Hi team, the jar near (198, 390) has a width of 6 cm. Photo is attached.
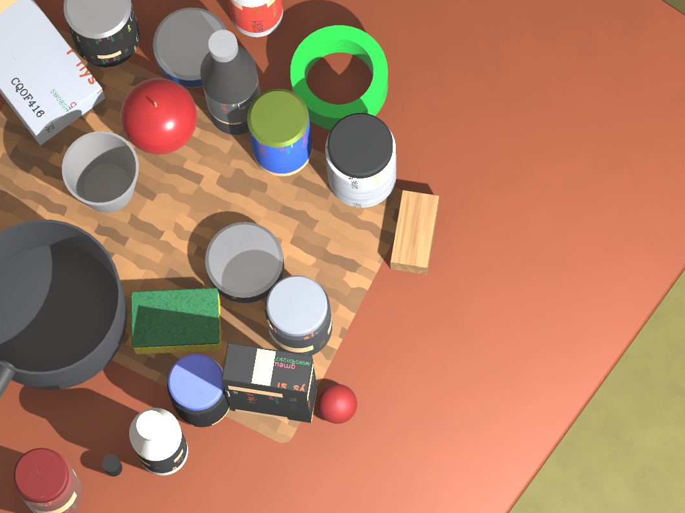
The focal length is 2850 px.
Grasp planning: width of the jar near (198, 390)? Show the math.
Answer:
True size = 6.0 cm (your figure)
No estimate is needed, so the answer is 6.0 cm.
